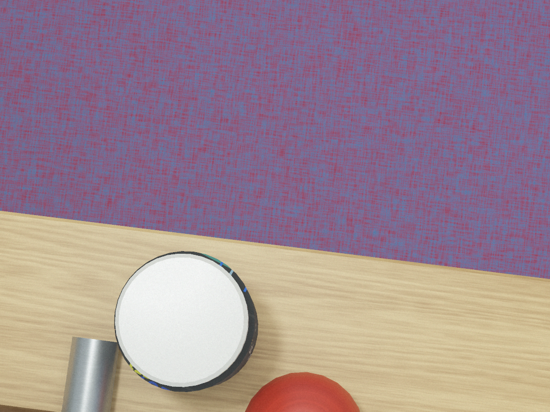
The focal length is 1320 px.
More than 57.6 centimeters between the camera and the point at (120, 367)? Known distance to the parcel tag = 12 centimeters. Yes.
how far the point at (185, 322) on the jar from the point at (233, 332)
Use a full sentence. The Euclidean distance from the point at (185, 322) on the jar to the point at (233, 332) measures 2.4 centimeters.
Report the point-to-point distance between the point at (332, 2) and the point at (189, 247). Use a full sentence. The point at (332, 2) and the point at (189, 247) are 69.4 centimeters apart.
